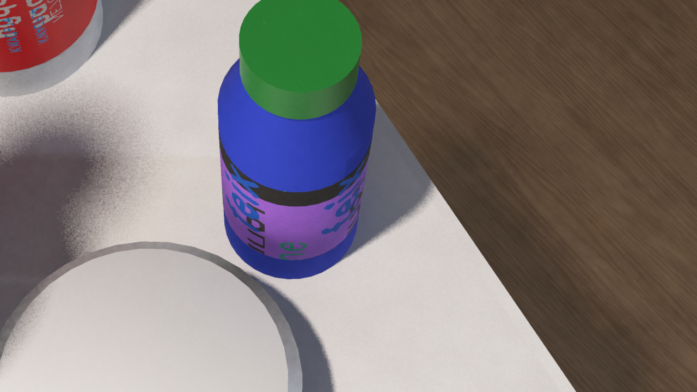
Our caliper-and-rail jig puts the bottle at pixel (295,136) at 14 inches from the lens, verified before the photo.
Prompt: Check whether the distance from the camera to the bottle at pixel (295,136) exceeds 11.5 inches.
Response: Yes

